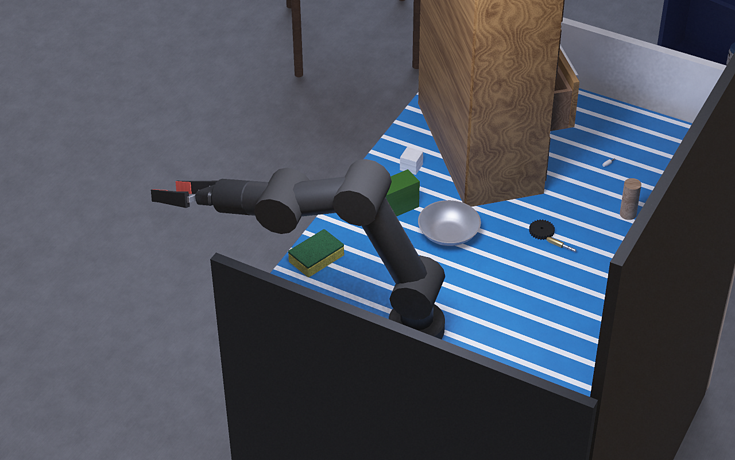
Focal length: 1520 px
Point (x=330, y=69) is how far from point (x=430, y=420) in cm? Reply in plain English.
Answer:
~230 cm
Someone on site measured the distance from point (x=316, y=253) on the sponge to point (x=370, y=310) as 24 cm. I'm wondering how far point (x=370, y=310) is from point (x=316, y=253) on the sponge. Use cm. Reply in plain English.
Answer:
It's 24 cm, as stated.
